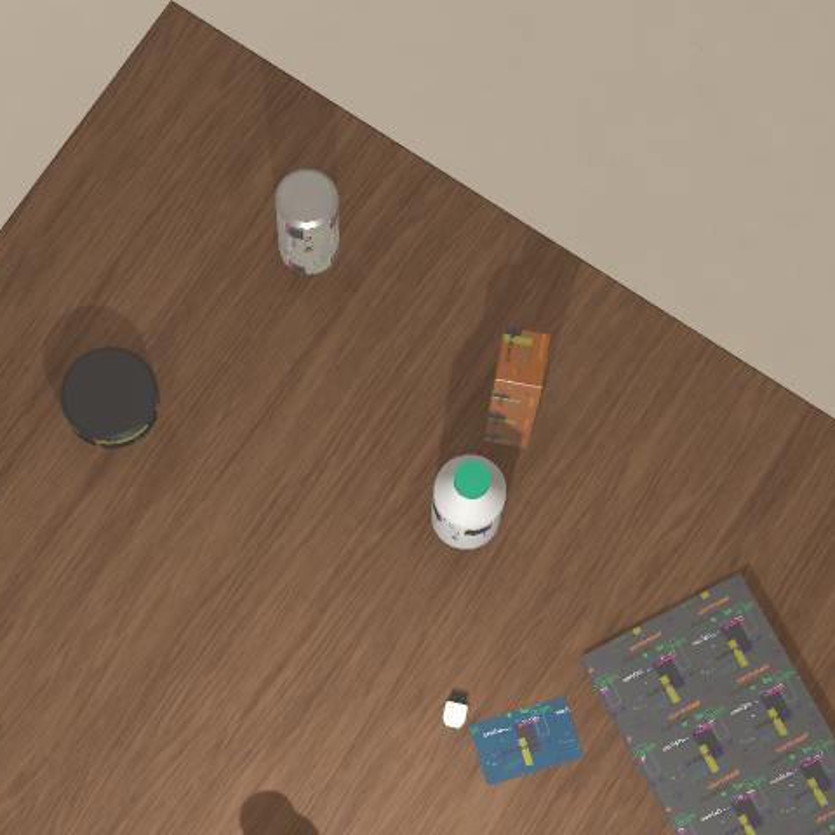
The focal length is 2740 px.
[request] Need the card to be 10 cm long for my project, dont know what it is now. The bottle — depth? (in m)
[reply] 2.25
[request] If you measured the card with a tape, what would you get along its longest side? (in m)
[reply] 0.08
